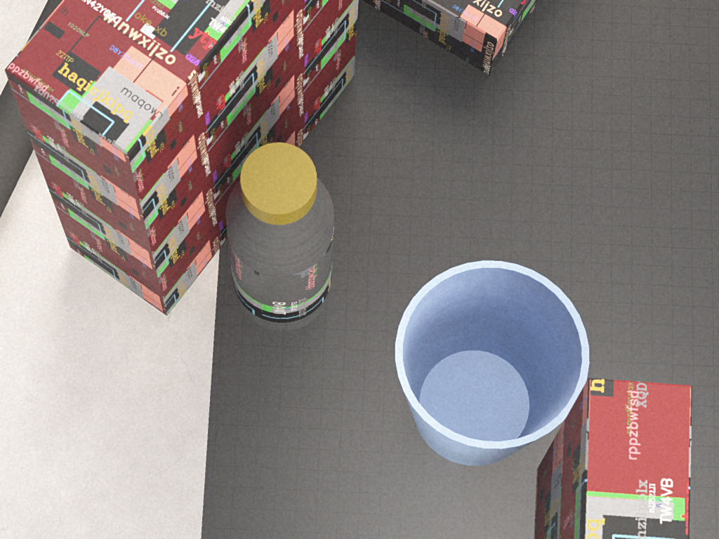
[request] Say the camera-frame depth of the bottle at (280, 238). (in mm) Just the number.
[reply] 792
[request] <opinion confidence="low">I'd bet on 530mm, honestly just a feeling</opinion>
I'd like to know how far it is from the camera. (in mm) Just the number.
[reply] 792
